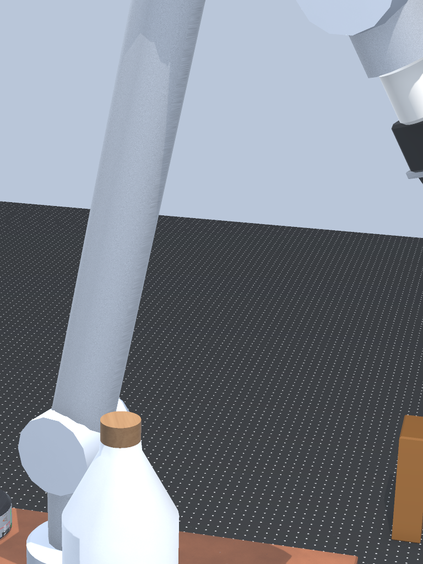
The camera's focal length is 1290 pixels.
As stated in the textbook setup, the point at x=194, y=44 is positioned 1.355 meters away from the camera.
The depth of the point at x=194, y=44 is 1.355 meters.
